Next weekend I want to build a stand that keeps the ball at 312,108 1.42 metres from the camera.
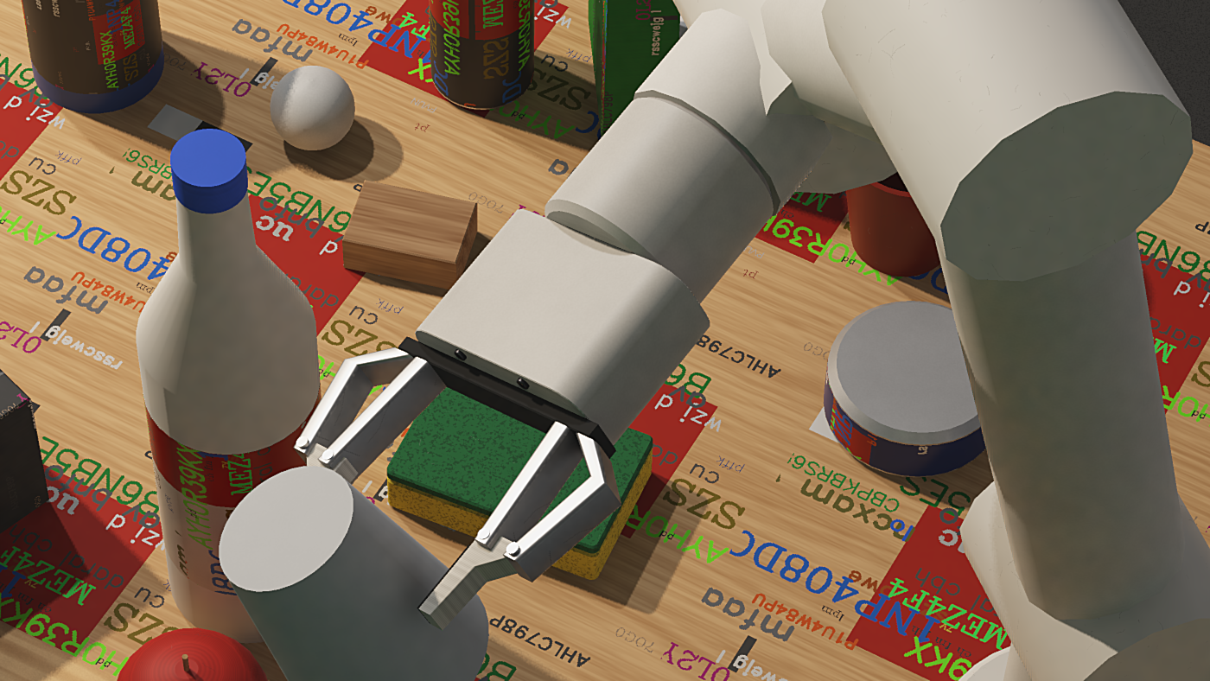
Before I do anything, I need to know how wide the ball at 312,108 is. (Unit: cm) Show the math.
Distance from the camera ≈ 180.2 cm
Endpoints: (270, 108), (354, 108)
Size in the image = 354 - 270 = 84 px
Focal length ≈ 3600 px
Physical size = distance from the camera × size in the image / focal length = 180.2 × 84 / 3600 = 4.2 cm
